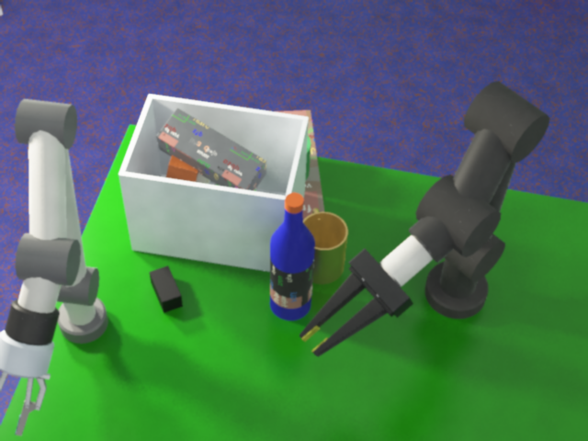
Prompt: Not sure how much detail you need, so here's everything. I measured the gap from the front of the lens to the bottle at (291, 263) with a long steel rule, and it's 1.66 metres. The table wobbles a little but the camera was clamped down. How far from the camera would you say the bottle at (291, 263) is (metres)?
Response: 1.66 metres

